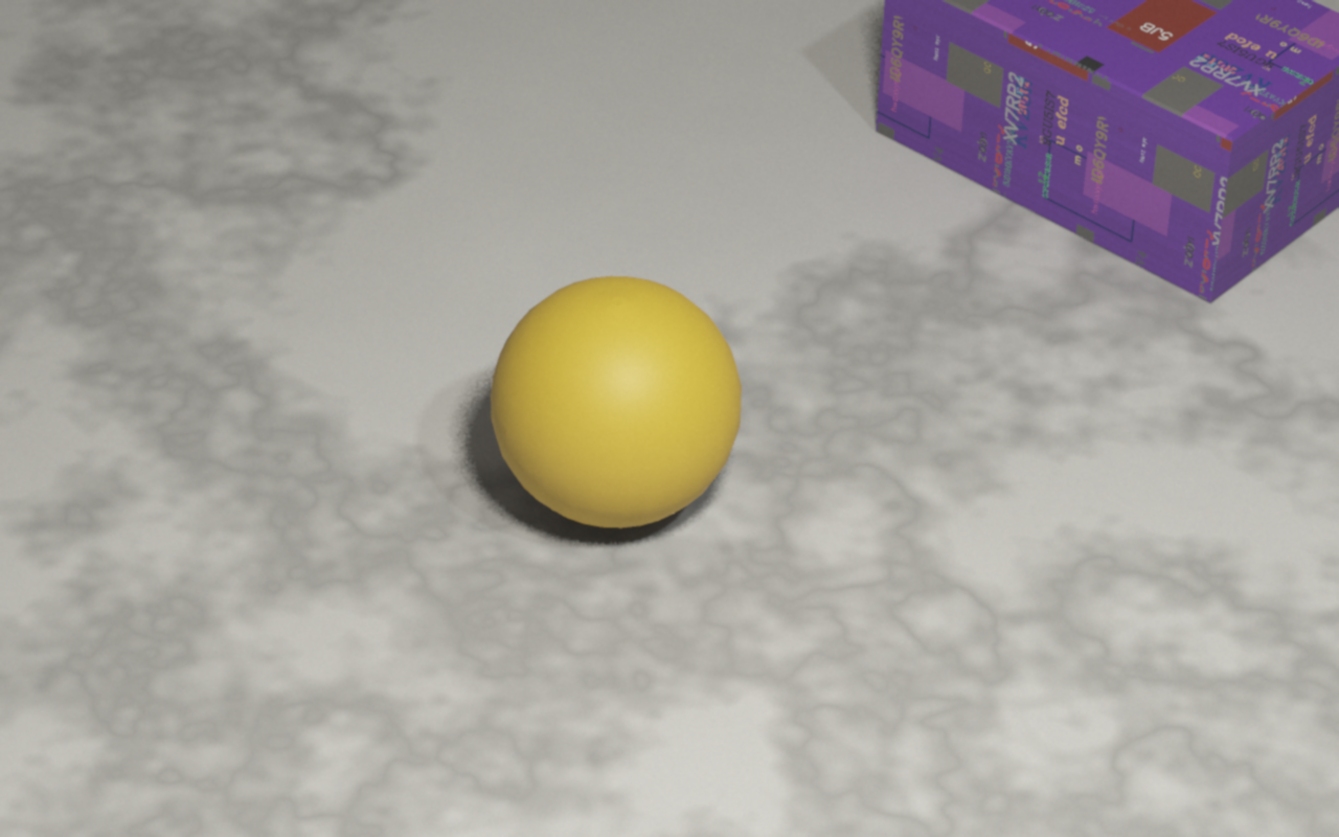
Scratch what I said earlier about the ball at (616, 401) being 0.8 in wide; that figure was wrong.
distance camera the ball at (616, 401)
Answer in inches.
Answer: 41.1 in
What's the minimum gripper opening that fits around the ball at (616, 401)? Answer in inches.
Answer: 2.6 in
